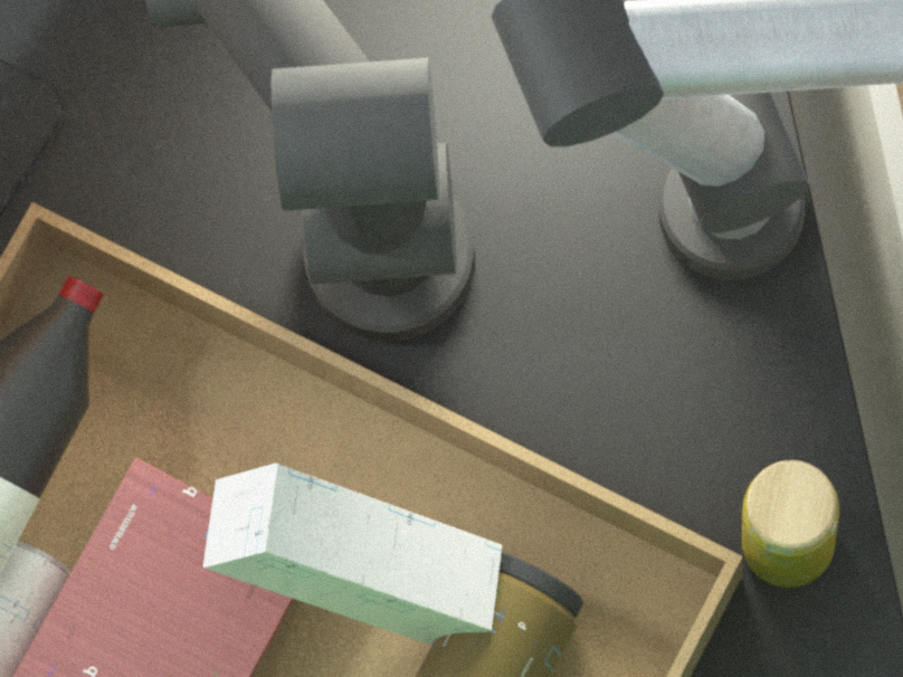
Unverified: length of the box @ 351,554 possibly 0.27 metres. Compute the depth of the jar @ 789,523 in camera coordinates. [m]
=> 3.31 metres.
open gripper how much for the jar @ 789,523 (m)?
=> 0.07 metres.
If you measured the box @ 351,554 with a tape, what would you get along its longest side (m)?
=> 0.22 metres.
